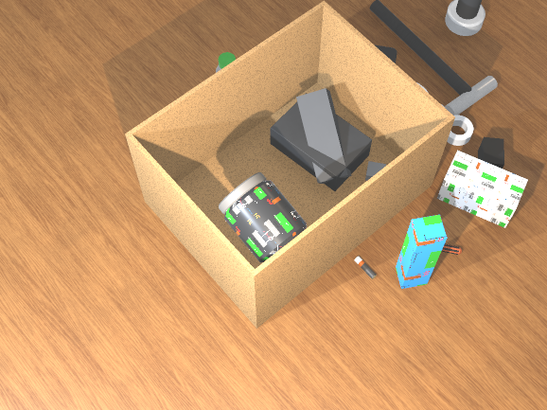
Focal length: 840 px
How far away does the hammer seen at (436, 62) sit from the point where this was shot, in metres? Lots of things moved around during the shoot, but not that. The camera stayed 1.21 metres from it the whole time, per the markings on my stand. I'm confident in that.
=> 1.21 metres.
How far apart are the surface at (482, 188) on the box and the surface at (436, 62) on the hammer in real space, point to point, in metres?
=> 0.23 metres.
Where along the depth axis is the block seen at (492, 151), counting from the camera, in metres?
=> 1.12 metres.
